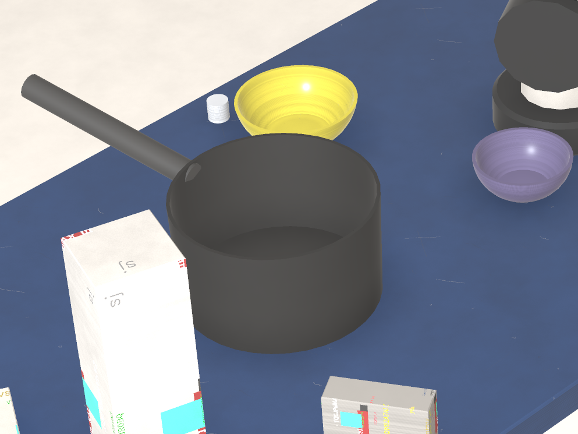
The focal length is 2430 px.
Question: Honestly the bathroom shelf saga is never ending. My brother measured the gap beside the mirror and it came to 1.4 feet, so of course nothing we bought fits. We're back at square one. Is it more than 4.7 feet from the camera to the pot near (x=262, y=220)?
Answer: yes

